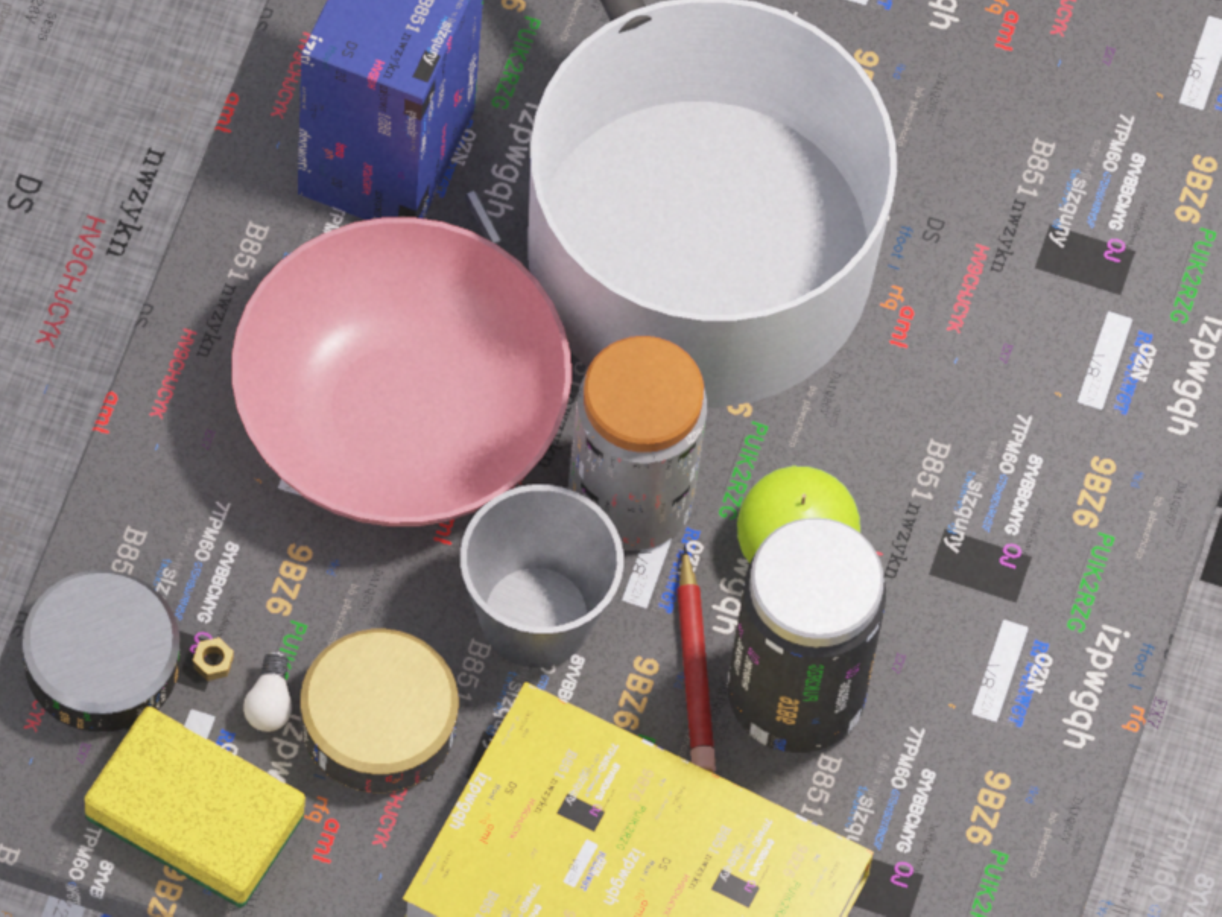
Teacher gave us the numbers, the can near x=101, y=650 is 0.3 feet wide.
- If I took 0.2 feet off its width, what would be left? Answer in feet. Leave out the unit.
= 0.1
